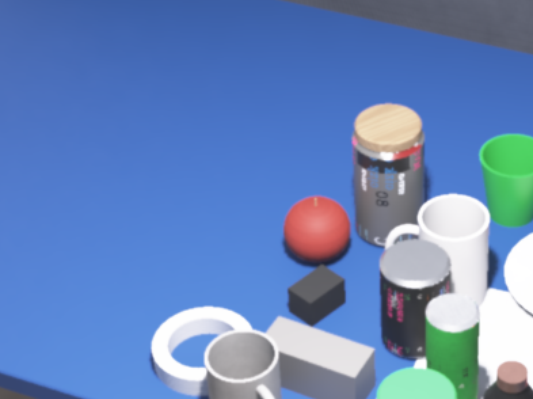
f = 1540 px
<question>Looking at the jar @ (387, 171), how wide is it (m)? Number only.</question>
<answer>0.08</answer>
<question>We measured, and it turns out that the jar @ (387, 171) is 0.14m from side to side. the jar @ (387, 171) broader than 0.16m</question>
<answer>nope</answer>
